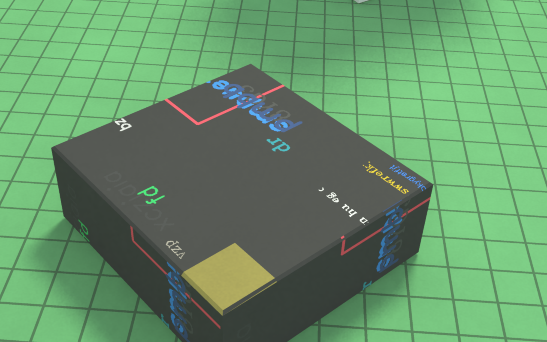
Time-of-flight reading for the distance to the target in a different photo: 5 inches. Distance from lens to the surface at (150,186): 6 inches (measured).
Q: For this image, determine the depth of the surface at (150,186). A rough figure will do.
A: 6 inches.
